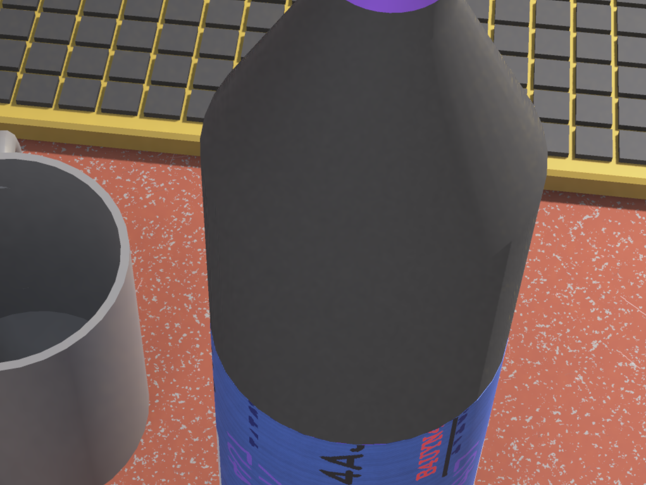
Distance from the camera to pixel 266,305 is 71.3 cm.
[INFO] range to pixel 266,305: 71.3 cm.
